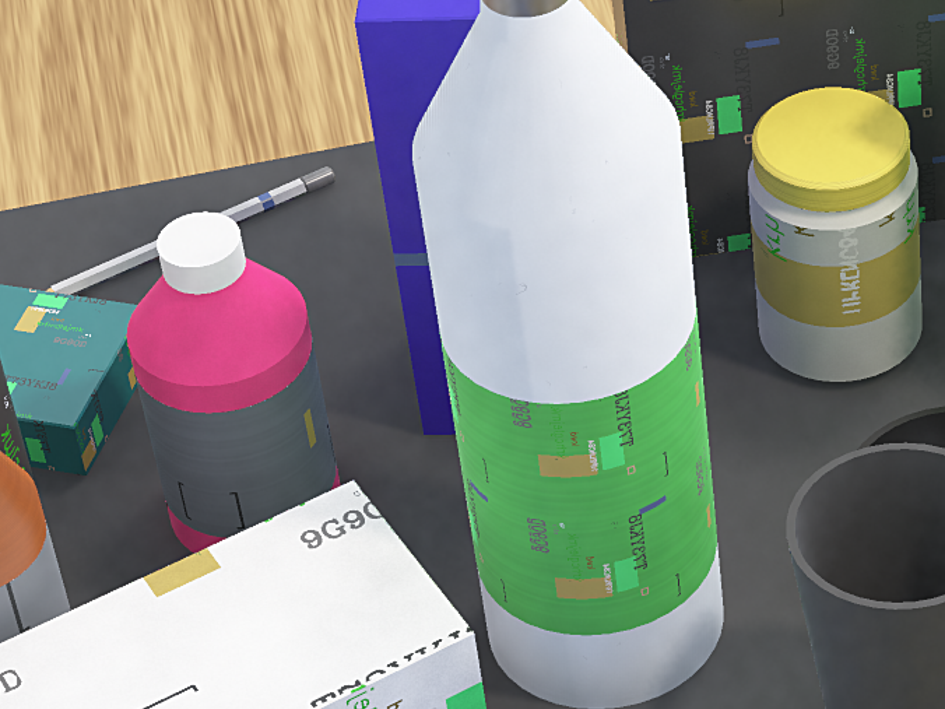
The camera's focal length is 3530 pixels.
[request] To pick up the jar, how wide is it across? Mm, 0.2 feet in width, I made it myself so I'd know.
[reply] 0.2 feet.
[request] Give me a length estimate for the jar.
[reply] 0.4 feet.
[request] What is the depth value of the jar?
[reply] 4.2 feet.
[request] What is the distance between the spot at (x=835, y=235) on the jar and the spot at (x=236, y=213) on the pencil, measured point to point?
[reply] 0.9 feet.
